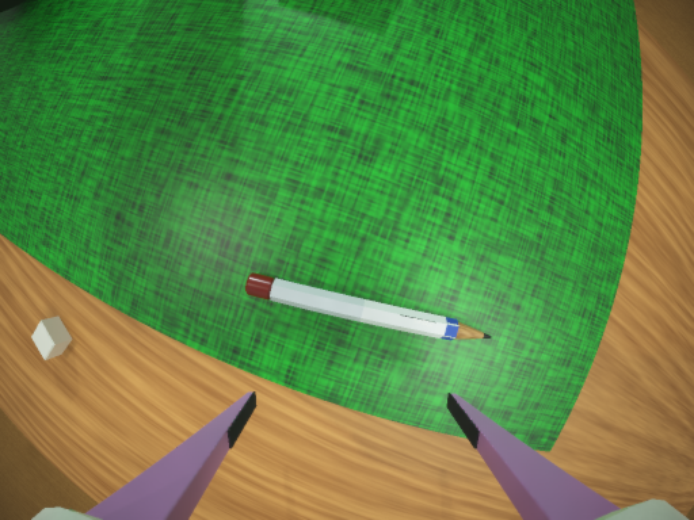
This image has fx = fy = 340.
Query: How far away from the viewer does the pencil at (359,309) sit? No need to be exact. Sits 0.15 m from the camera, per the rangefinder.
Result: Depth: 0.15 m.
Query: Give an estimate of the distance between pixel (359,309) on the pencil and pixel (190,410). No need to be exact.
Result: 0.11 m
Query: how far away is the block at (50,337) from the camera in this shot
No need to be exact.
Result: Depth: 0.14 m.
